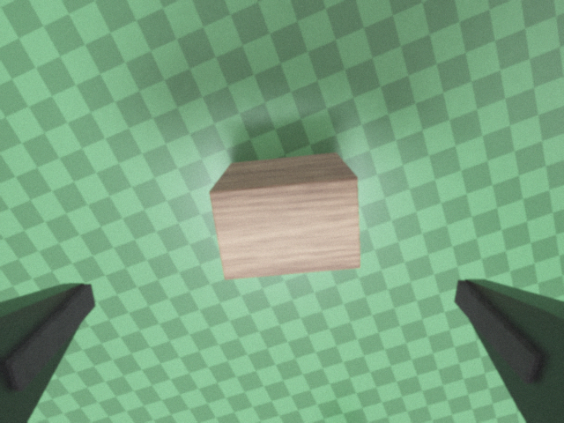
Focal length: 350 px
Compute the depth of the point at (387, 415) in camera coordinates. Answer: 0.258 m.
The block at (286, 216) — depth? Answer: 0.142 m.
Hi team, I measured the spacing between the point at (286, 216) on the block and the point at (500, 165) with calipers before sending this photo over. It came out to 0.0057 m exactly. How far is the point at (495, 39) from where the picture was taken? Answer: 0.176 m.
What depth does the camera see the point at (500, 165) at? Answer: 0.196 m.
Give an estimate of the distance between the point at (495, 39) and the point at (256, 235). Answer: 0.157 m.
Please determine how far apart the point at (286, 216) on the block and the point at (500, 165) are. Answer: That 0.0057 m doesn't fit this picture. I'd estimate 0.137 m.
